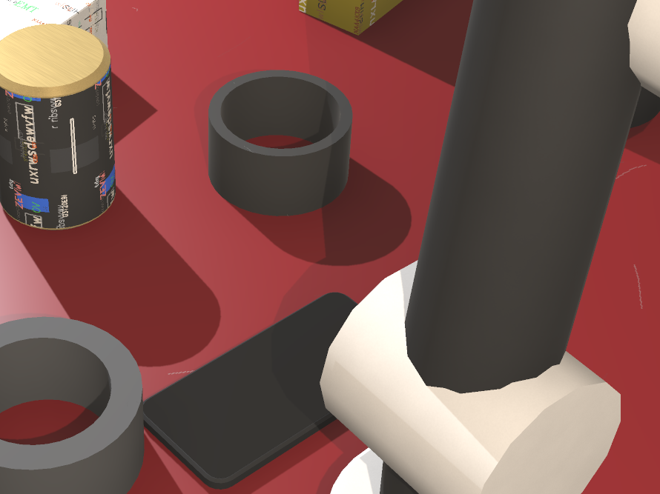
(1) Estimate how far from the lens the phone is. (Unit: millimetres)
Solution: 906 millimeters
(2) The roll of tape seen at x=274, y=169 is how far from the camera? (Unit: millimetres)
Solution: 1015 millimeters
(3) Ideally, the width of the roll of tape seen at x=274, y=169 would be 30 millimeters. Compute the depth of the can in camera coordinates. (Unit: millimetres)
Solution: 970 millimeters
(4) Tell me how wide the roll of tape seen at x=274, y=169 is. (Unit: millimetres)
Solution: 89 millimeters
